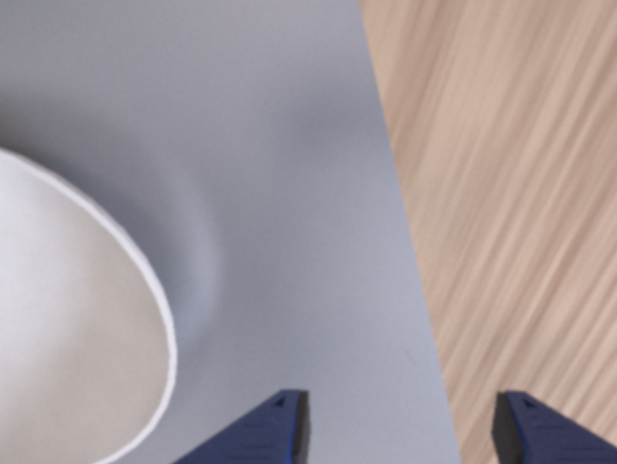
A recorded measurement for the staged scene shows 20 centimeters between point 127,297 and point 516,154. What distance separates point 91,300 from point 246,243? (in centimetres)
Around 9 centimeters.

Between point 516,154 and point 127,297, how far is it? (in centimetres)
20 centimeters.

